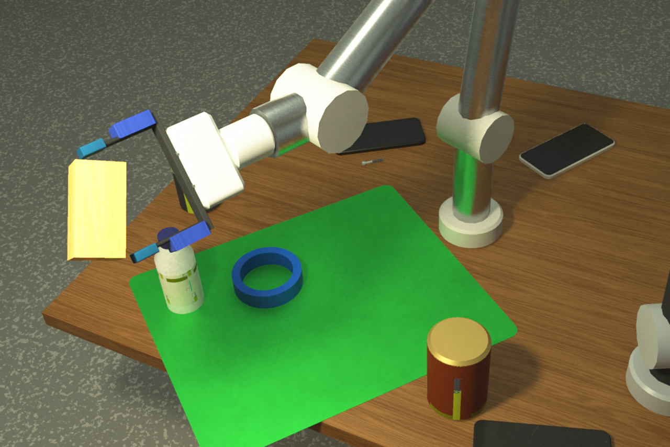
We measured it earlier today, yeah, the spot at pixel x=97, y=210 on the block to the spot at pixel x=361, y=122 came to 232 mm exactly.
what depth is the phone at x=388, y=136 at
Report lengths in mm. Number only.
1176

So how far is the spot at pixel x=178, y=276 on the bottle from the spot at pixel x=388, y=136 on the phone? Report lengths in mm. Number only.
388

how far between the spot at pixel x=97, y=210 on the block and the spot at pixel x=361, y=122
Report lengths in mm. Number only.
232

